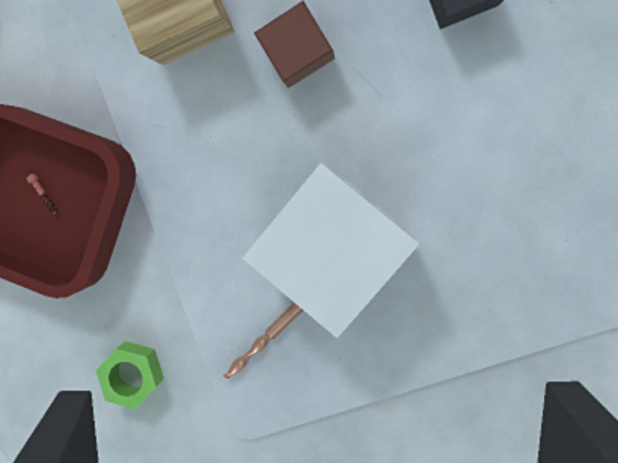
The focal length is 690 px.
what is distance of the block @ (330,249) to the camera About 32.8cm.
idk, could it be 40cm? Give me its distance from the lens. About 32.8cm.
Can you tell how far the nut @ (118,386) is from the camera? About 39.8cm.
